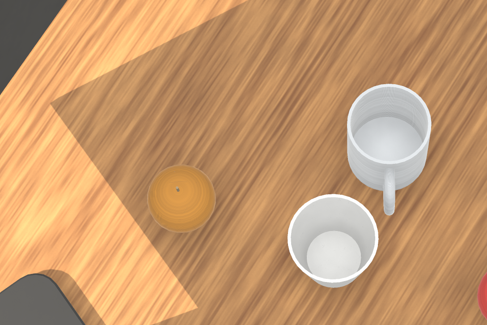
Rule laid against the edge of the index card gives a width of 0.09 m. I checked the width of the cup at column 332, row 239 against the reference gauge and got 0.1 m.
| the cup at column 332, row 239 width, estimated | 0.1 m |
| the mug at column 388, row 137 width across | 0.09 m |
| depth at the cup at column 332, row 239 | 1.83 m |
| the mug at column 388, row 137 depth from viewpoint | 1.86 m |
